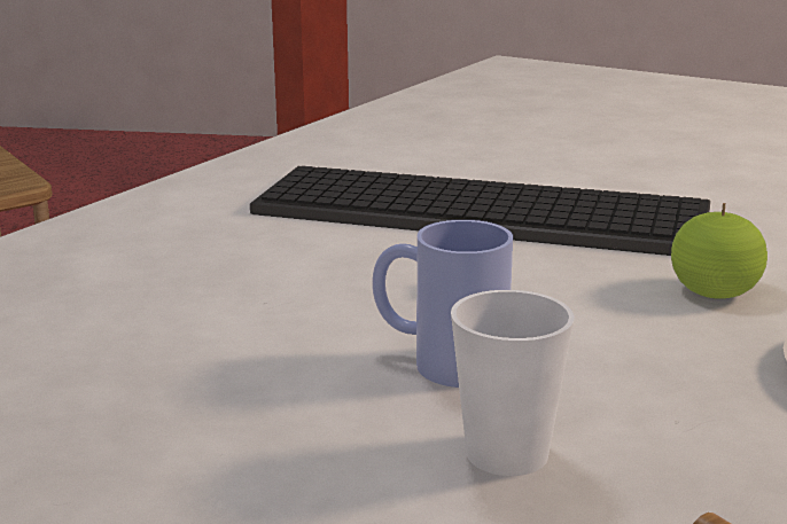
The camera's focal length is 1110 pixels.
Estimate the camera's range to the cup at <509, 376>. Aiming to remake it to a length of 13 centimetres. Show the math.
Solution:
Actual size ≈ 11.2 cm
Endpoints: (512, 290), (512, 475)
Size in the image = 475 − 290 = 185 px
Depth = focal length × actual size / size in the image = 1110 × 11.2 / 185 = 67.2 cm
